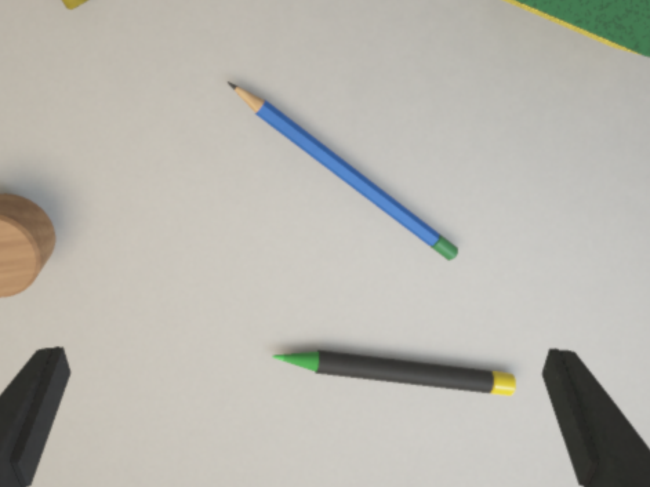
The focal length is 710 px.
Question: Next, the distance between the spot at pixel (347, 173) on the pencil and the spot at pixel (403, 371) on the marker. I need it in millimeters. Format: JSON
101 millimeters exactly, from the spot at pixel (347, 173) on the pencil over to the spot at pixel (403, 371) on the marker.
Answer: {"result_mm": 101}

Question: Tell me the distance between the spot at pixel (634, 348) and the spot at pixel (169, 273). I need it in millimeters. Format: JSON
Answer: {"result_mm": 231}

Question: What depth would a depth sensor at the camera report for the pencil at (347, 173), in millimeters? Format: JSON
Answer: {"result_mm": 297}

